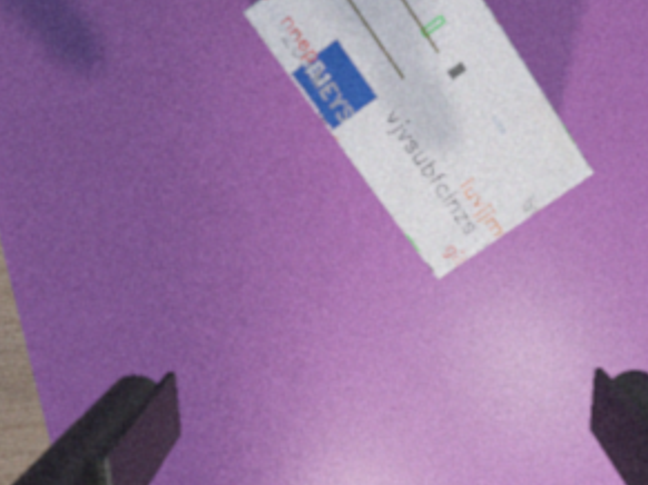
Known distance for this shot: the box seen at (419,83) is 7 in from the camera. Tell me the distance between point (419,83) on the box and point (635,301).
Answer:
6.7 in
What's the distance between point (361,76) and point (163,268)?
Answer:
5.8 in
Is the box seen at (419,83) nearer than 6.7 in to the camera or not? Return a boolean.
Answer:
false
